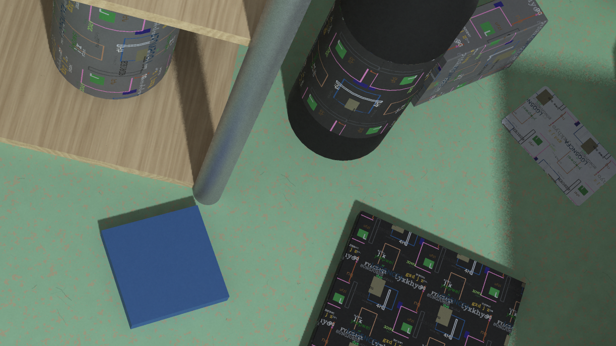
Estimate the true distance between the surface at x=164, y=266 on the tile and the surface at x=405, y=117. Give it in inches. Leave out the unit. 8.6
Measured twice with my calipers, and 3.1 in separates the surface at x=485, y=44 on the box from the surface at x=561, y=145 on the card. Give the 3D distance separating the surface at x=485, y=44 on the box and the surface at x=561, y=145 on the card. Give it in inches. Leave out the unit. 3.1
